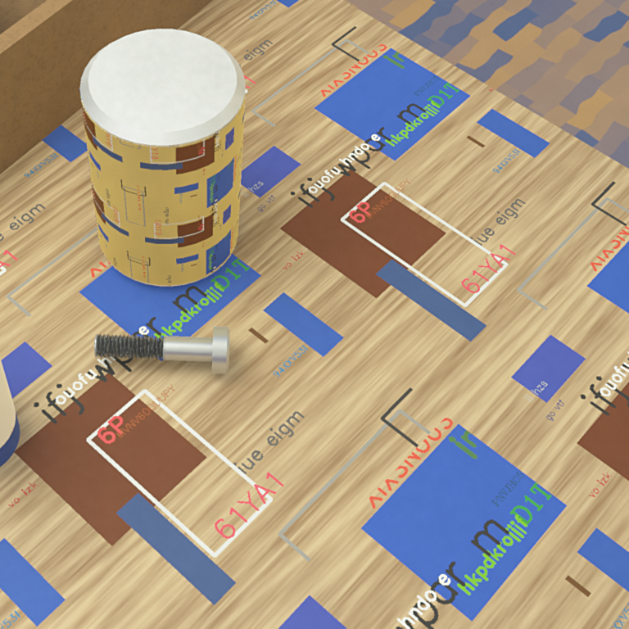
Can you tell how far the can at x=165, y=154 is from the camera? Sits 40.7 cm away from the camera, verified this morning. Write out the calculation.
Depth = 40.7 cm, as given
No estimate is needed, so the answer is 40.7 cm.
